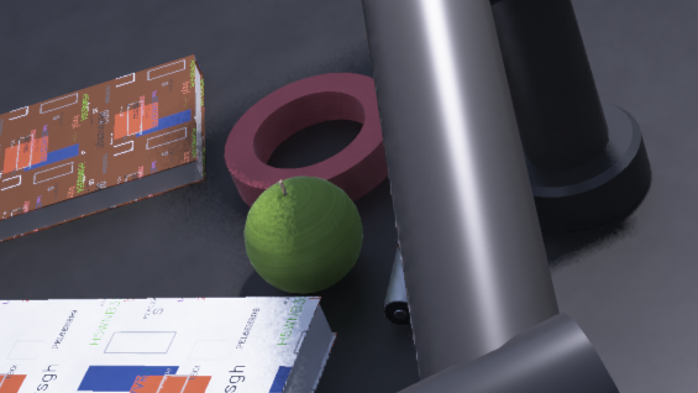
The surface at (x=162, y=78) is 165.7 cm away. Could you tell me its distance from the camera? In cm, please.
165.7 cm
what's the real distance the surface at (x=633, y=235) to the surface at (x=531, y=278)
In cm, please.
58.2 cm
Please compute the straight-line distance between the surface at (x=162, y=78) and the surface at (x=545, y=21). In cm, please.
47.6 cm
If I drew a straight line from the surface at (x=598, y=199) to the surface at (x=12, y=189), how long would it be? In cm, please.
52.1 cm
